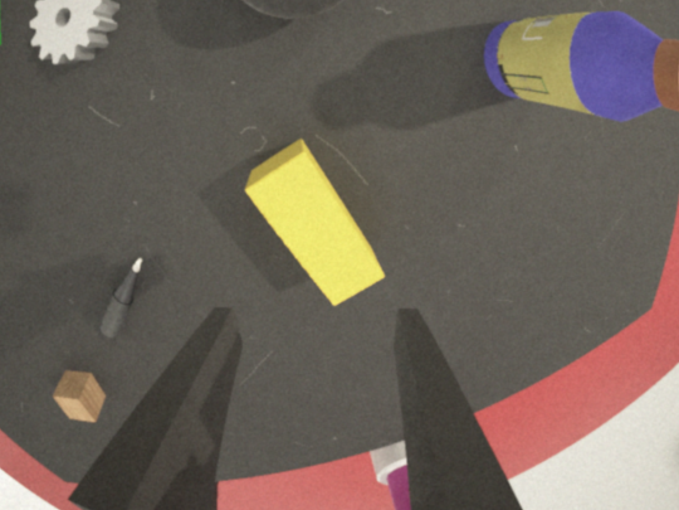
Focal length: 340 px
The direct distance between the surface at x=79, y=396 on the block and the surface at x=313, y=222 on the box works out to 27.3cm.
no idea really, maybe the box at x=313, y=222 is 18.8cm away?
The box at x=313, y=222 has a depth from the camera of 17.7cm.
